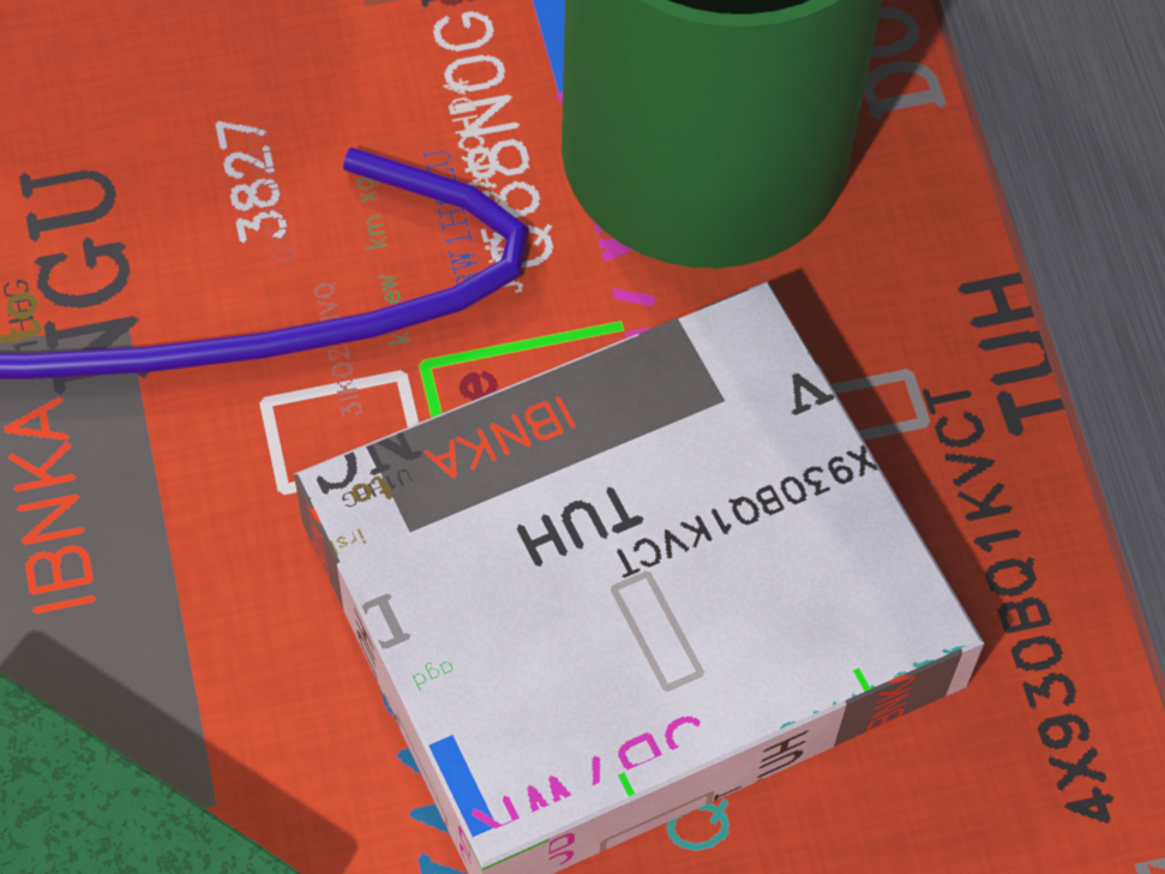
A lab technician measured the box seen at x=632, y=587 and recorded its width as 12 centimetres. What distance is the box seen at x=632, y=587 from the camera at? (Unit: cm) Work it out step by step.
Real size = 12.0 cm (from the question)
Edges: (383, 691), (879, 468)
Size in the image = √((879 − 383)² + (691 − 468)²) = 544 px
Focal length ≈ 2550 px
Distance = focal length × real size / size in the image = 2550 × 12.0 / 544 = 56.2 cm
